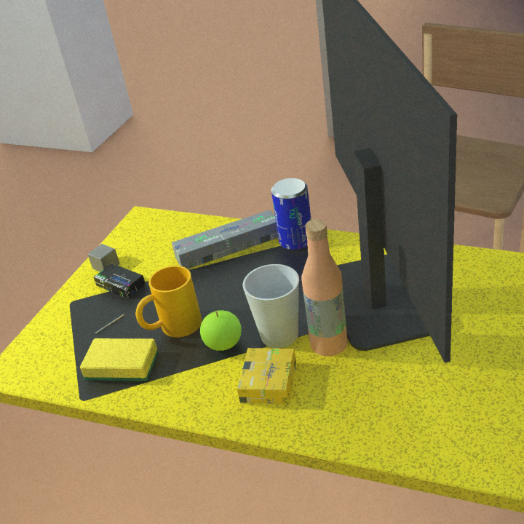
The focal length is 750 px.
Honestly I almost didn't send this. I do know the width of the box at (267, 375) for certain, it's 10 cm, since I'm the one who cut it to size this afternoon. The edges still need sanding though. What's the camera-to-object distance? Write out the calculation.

Actual size = 10.0 cm (as stated)
Edge pixels: (241, 375), (293, 376)
Size in pixels = sqrt((293 - 241)**2 + (376 - 375)**2) = 52 px
Distance = focal length * actual size / size in pixels = 750 * 10.0 / 52 = 144.2 cm
